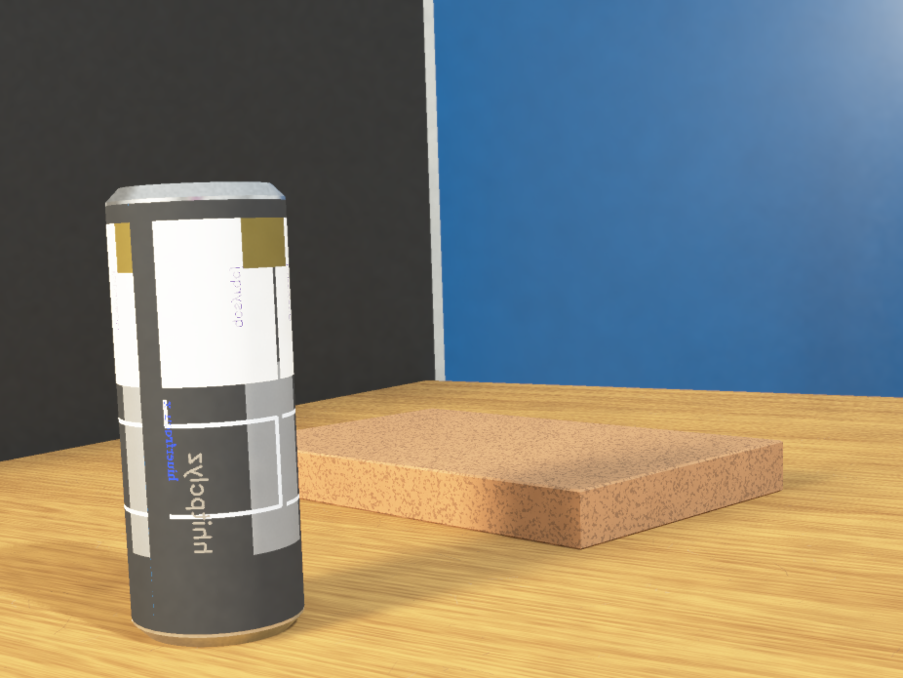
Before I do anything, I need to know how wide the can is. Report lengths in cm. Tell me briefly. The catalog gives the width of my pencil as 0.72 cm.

Somewhere near 5.1 cm.

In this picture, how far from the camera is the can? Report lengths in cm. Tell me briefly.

37.3 cm.

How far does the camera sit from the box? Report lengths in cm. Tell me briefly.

Its depth is about 52 cm.

